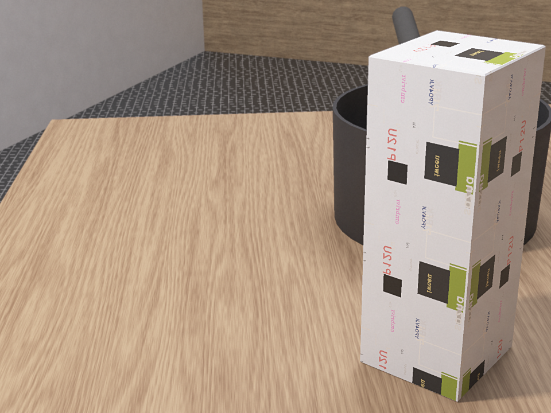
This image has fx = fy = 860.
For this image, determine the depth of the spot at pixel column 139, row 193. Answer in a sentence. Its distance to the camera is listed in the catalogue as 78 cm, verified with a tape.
The z-distance from the camera to the spot at pixel column 139, row 193 is 78 cm.
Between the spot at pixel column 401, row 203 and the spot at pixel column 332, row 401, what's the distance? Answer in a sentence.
A straight line from the spot at pixel column 401, row 203 to the spot at pixel column 332, row 401 would be 12.1 cm long.
